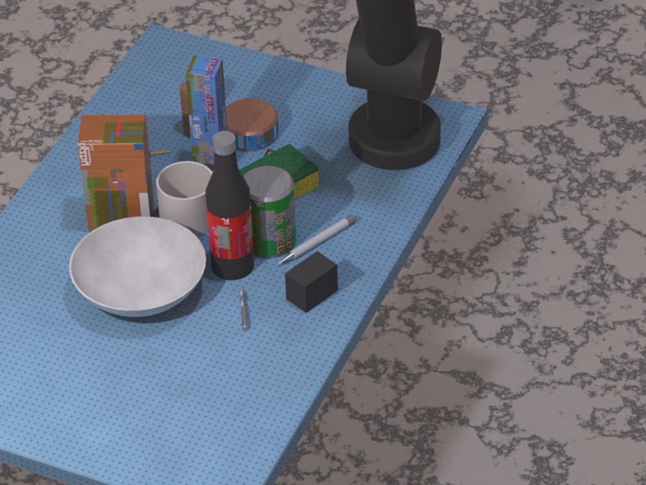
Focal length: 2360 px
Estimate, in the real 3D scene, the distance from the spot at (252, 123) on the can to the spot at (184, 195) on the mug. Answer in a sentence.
That's roughly 0.16 meters.
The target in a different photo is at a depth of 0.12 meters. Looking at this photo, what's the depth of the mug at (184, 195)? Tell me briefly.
3.35 meters or so.
